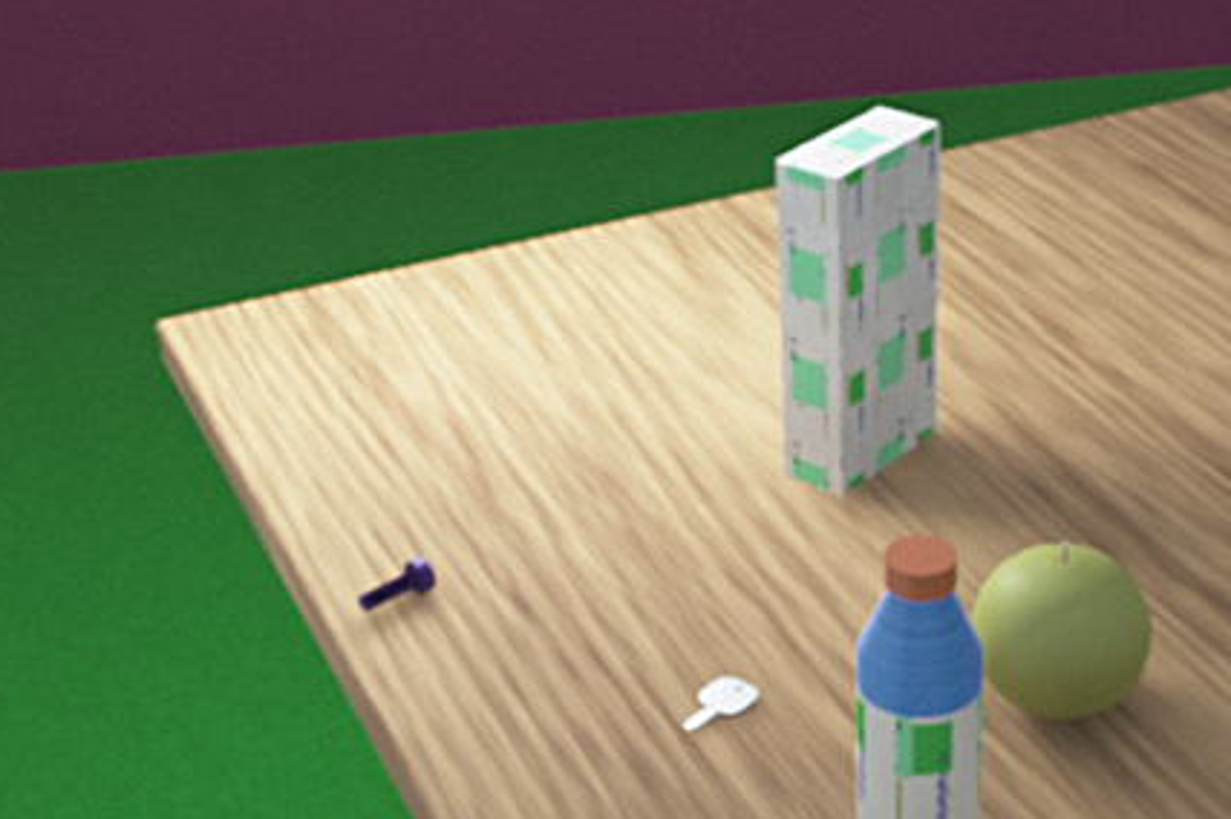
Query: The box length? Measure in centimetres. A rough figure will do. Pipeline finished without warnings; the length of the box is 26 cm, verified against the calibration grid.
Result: 26 cm.
